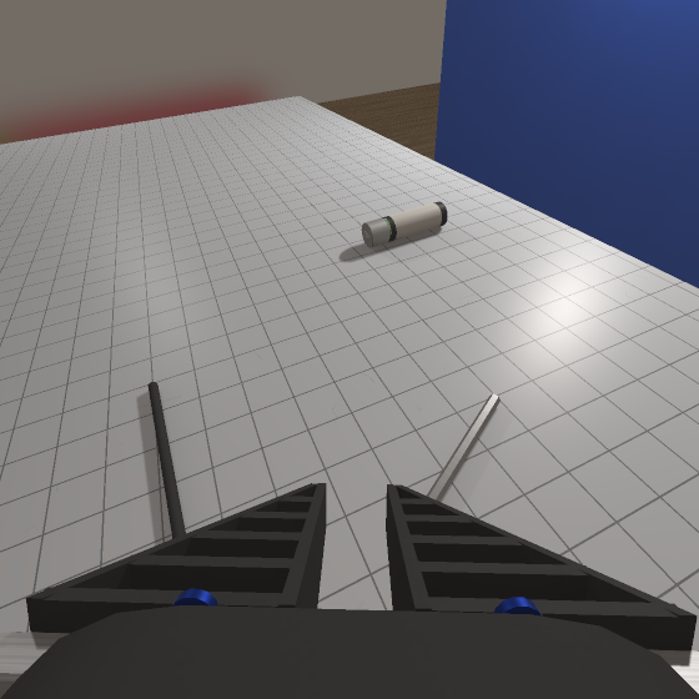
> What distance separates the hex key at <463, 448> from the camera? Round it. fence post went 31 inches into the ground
6 inches
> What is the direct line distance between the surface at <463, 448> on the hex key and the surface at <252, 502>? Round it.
3 inches
